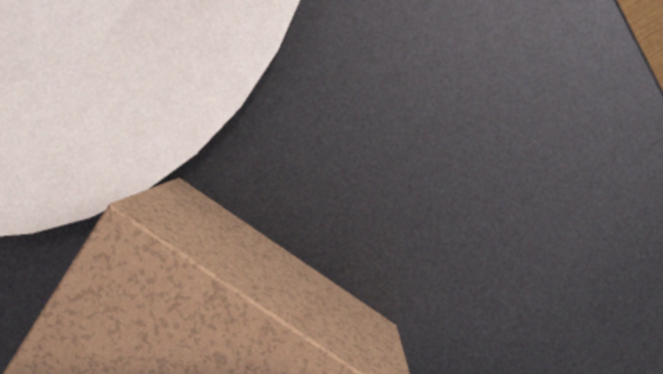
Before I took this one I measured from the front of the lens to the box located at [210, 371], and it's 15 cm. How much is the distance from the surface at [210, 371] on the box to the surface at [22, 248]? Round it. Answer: 10 cm
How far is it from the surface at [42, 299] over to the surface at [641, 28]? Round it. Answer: 98 cm
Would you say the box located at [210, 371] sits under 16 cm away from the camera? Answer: Yes
